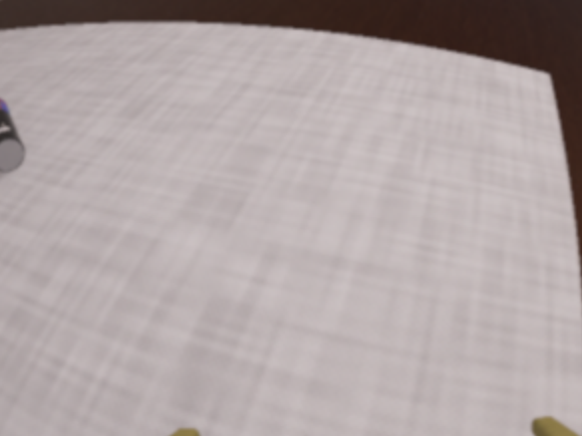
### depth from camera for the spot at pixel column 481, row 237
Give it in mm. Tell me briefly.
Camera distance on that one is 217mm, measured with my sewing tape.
Using the given value, 217mm.

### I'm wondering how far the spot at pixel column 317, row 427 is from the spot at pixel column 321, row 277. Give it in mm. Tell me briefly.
Straight line: 71mm.

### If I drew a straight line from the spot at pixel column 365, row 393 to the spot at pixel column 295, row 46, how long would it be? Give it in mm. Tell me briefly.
302mm

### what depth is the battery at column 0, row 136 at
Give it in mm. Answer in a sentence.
That's 273mm.

